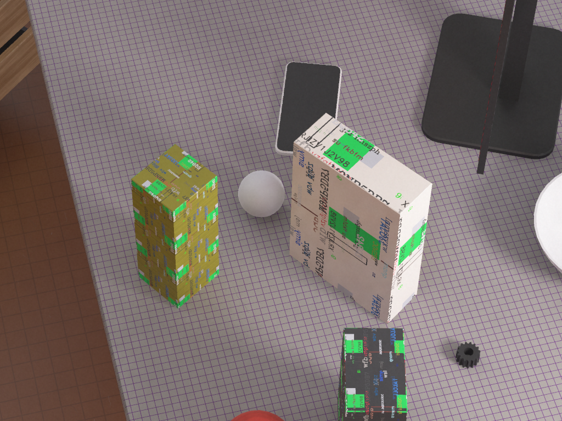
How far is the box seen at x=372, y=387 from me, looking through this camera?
1.89 m.
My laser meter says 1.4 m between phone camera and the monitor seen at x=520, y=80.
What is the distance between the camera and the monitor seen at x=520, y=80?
1.4 m.
